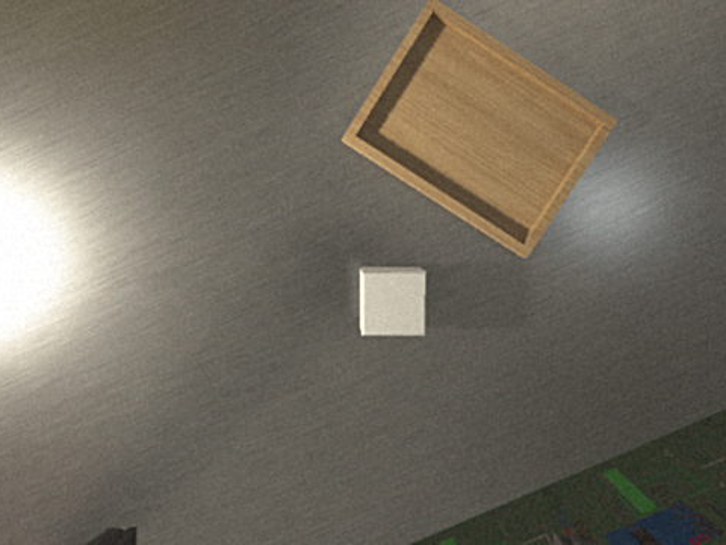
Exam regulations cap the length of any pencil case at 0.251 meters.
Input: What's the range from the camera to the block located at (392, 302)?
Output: ~0.39 meters
